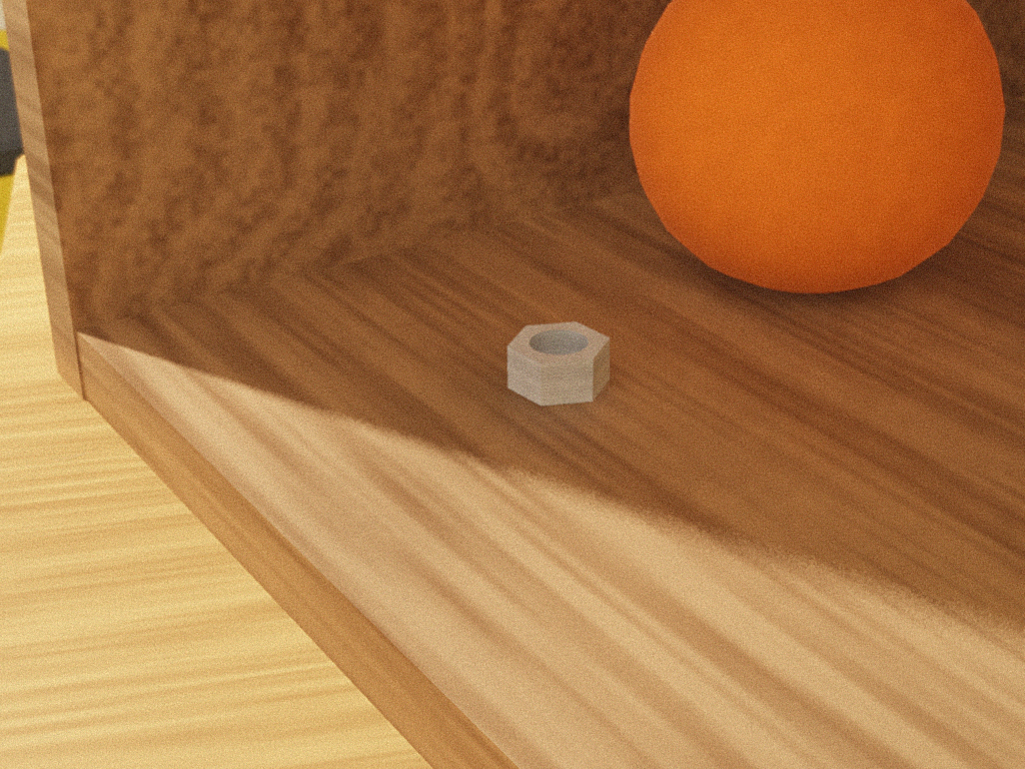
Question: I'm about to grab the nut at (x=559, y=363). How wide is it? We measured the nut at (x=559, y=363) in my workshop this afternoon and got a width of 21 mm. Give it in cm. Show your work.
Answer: True size ≈ 2.1 cm, as given
There's nothing to calculate: the width is 2.1 cm.
